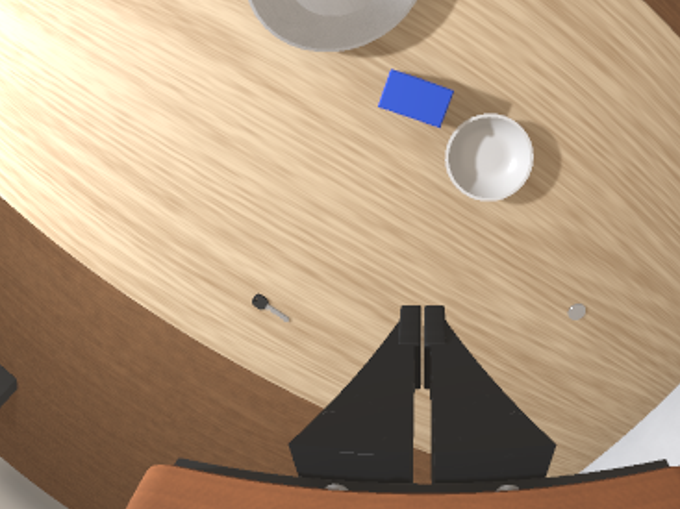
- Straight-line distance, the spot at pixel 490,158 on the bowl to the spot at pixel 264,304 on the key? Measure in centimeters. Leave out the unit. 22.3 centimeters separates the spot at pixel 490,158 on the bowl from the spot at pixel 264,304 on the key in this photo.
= 22.3
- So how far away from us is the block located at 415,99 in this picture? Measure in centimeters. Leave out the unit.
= 24.4
